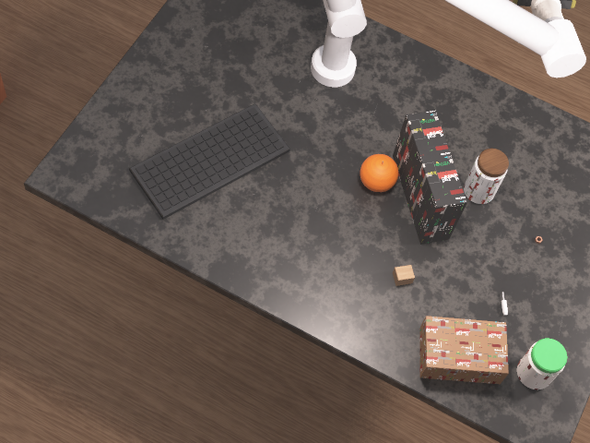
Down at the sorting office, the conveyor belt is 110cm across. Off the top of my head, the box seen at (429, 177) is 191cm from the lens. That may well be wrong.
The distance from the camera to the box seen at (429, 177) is 194cm.
